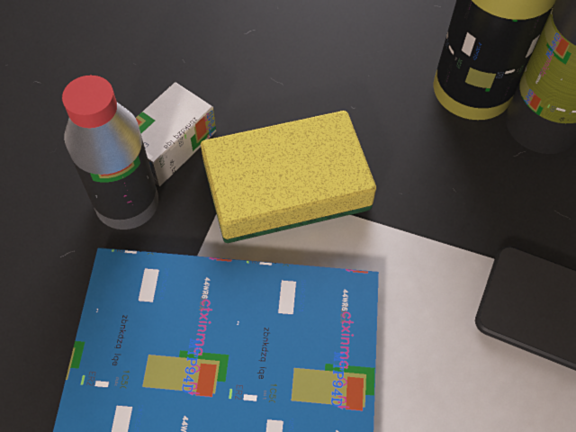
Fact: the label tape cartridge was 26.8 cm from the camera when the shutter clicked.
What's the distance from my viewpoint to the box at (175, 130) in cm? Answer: 53.6
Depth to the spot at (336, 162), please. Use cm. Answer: 52.5
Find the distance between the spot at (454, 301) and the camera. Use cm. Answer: 50.6
